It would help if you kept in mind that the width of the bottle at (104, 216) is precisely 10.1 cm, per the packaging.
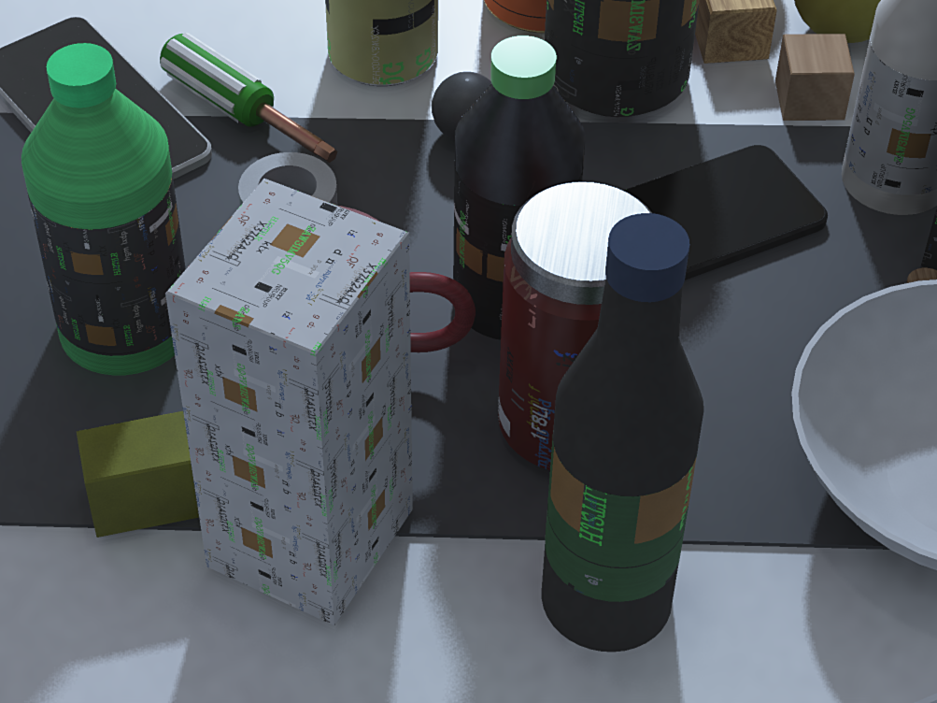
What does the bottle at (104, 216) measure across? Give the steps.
Physical span ≈ 10.1 cm, as given
So the width is 10.1 cm.
